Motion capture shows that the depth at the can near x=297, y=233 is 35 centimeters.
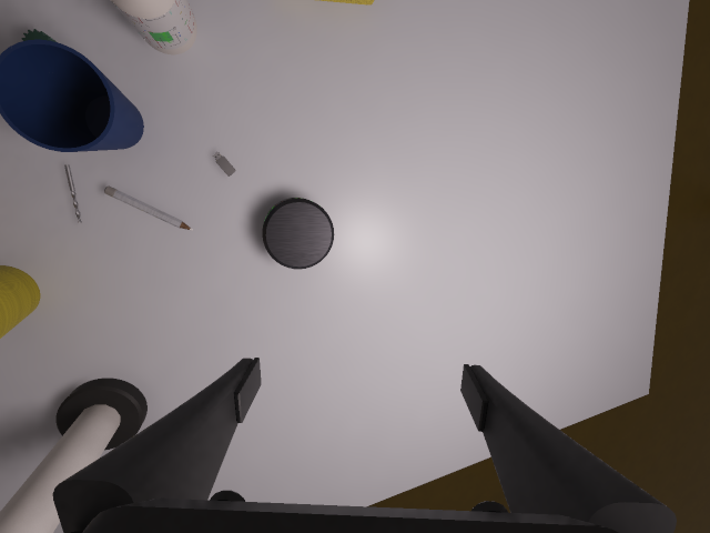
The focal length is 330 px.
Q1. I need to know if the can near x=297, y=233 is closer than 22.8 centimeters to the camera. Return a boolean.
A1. False

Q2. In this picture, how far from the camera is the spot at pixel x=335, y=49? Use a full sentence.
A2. The z-distance from the camera to the spot at pixel x=335, y=49 is 34.6 centimeters.

